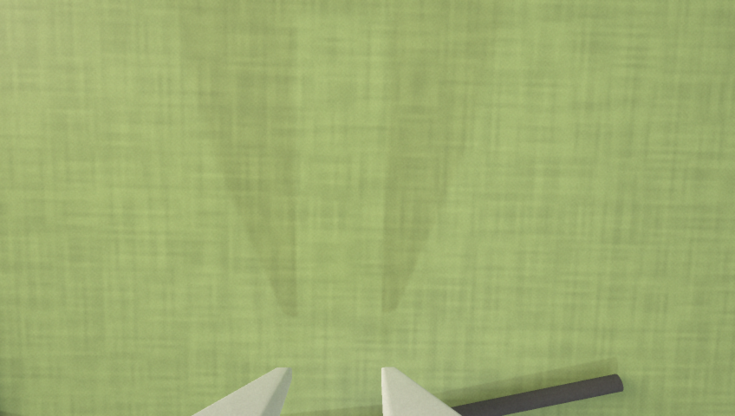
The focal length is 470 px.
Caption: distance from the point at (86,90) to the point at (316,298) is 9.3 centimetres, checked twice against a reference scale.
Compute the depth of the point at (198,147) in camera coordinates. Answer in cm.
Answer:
14.2 centimetres
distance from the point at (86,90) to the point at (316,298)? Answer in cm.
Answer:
9.3 centimetres
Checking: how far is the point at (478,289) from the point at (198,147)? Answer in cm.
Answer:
9.7 centimetres
